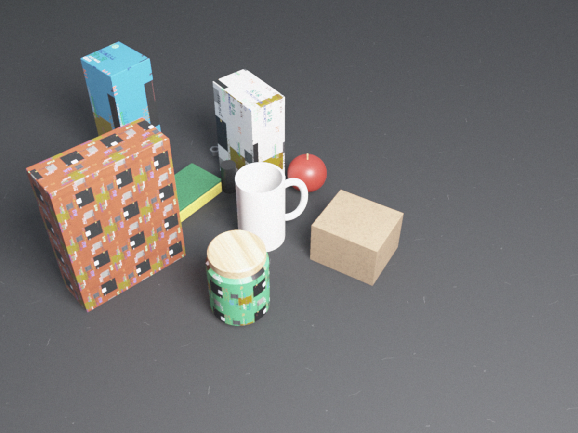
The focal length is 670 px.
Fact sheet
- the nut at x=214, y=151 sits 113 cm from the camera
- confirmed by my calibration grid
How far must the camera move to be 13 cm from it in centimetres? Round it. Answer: 100
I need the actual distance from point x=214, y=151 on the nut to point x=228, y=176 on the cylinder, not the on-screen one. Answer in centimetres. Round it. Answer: 11
